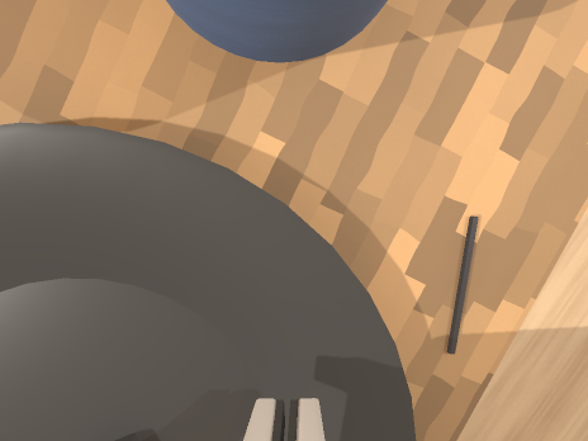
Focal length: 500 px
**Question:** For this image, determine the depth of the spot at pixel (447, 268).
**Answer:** Approximately 16.6 centimeters

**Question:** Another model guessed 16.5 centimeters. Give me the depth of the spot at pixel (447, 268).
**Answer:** Approximately 16.6 centimeters

